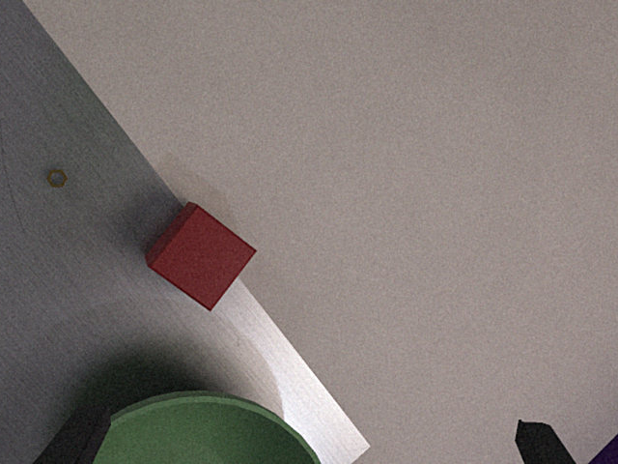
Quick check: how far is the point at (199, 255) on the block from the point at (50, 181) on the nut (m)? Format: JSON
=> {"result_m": 0.092}
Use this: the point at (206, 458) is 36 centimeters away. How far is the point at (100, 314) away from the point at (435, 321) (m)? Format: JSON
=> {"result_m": 0.204}
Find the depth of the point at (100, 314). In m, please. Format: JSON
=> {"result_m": 0.34}
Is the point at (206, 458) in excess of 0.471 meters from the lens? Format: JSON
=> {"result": false}
